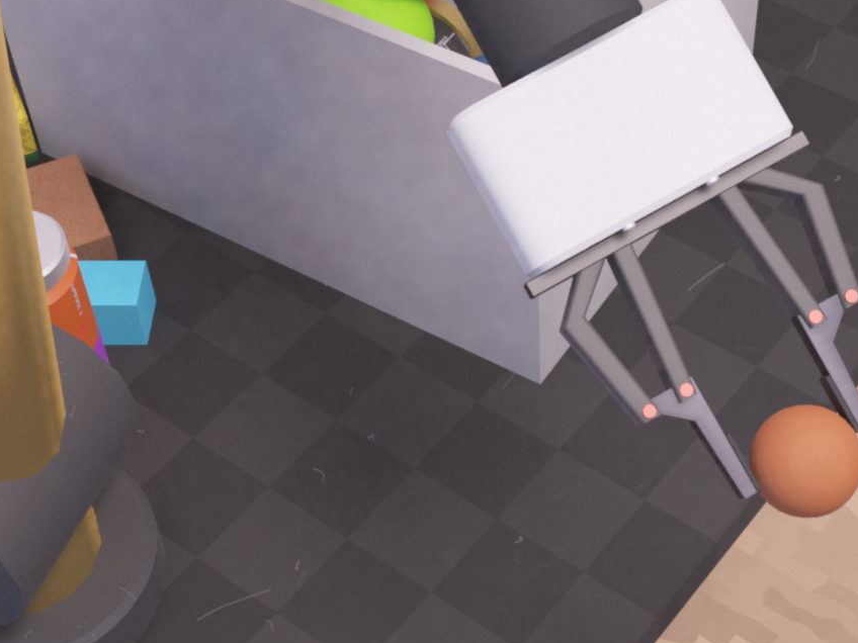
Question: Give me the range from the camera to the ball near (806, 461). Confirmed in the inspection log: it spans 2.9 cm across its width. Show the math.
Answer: True span ≈ 2.9 cm (from the question)
Opposite edges: (766, 421), (846, 501)
Span in the image = √((846 − 766)² + (501 − 421)²) = 113 px
Focal length ≈ 1770 px
Depth = focal length × true span ÷ span in the image = 1770 × 2.9 ÷ 113 = 45.4 cm
